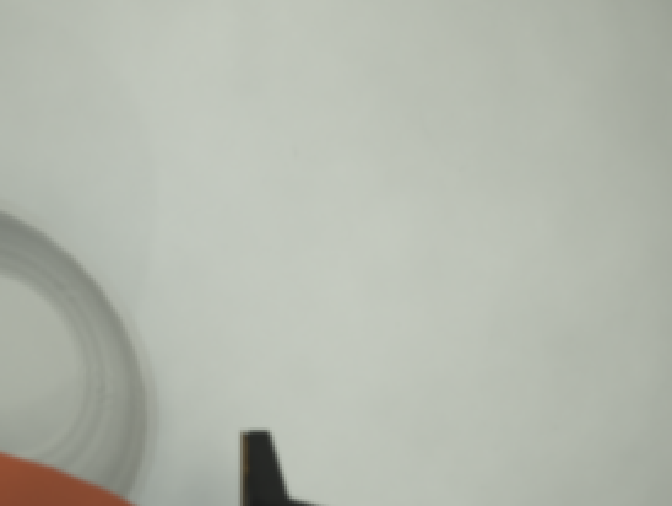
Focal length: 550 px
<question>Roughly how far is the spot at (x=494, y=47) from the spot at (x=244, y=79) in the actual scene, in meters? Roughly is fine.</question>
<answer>0.08</answer>
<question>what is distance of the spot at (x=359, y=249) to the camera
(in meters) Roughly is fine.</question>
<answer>0.18</answer>
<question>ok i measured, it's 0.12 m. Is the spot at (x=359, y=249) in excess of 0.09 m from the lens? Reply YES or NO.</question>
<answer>YES</answer>
